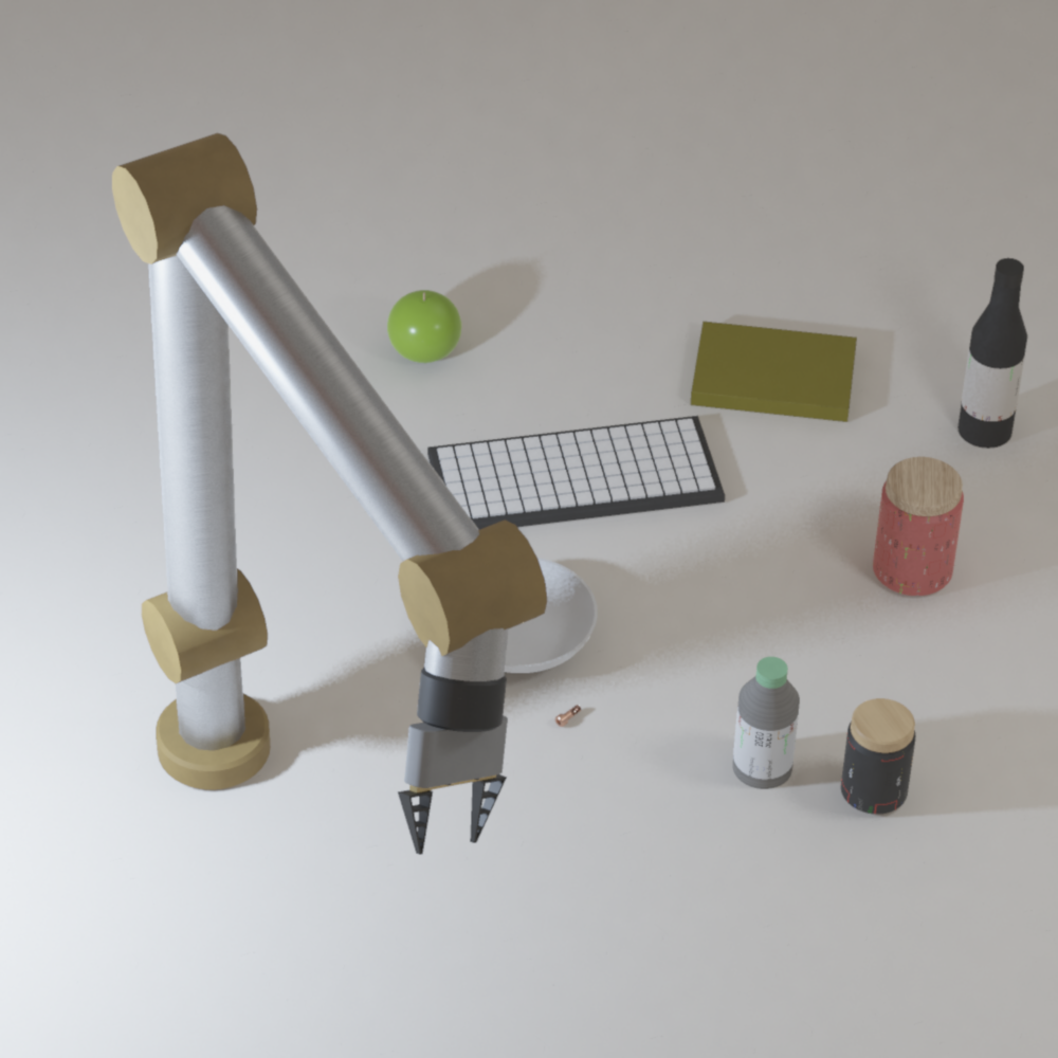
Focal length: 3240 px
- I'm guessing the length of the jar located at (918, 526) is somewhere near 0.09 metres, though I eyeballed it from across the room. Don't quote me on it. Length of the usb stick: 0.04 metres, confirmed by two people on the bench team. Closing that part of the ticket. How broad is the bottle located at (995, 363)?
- 0.06 metres
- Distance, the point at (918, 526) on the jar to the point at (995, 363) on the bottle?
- 0.26 metres
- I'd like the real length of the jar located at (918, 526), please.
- 0.15 metres
